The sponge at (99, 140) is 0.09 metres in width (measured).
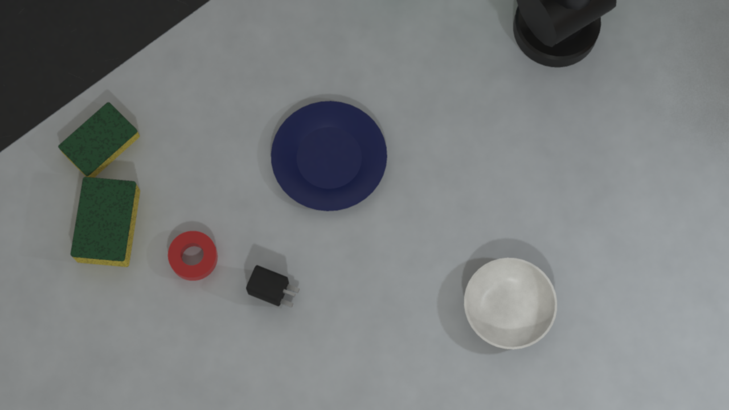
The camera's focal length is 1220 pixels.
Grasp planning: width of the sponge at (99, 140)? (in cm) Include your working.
Actual span ~ 9.0 cm (given)
There's nothing to calculate: the width is 9.0 cm.
